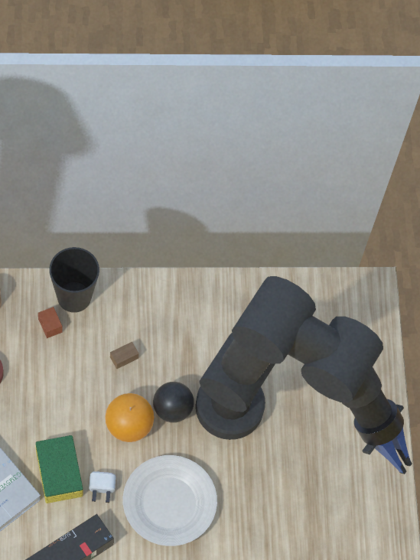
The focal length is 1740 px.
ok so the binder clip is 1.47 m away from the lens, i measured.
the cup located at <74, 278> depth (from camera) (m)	2.92
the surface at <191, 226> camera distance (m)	3.25
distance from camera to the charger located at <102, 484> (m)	2.77
